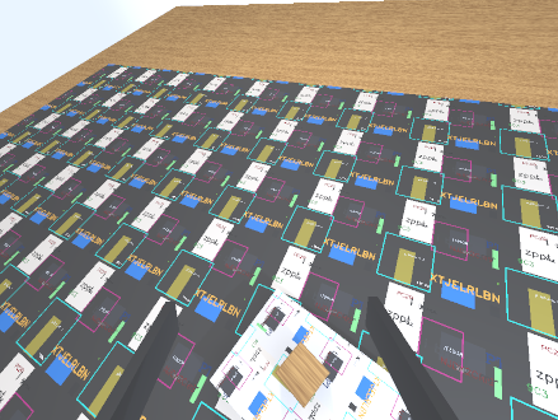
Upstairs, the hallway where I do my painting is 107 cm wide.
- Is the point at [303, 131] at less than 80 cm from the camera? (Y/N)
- Y.
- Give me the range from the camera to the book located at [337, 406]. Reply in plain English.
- I'd estimate 30 cm.
